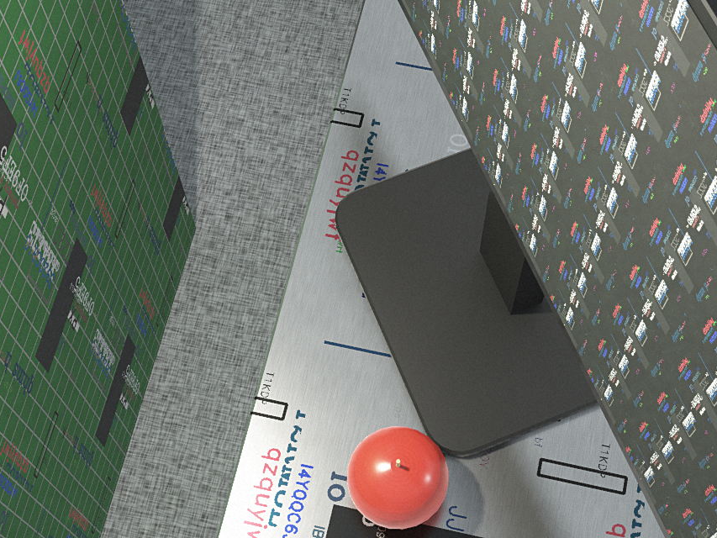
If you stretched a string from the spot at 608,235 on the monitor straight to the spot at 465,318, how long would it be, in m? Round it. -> ~0.3 m
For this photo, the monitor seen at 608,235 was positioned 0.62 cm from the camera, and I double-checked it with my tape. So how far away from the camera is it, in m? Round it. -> That 0.62 cm doesn't fit this picture. I'd estimate 0.62 m.
